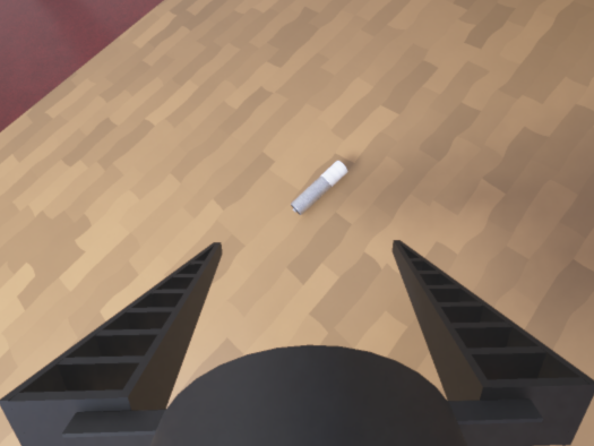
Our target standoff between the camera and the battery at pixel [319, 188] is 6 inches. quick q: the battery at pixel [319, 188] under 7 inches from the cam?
no
